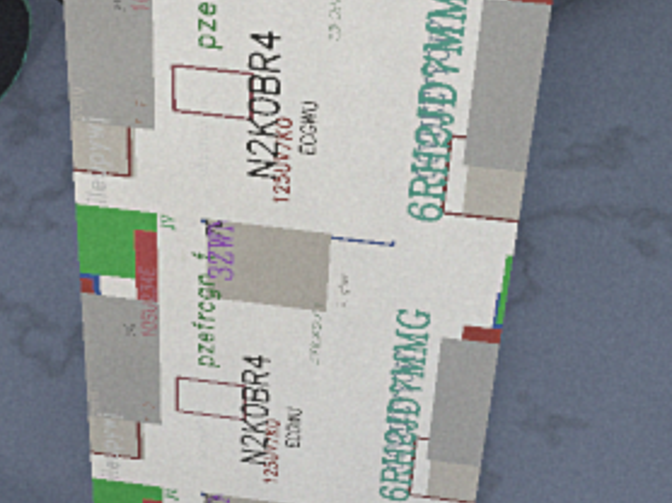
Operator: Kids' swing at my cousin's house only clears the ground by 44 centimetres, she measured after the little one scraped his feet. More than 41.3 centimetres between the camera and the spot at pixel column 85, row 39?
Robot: Nope.
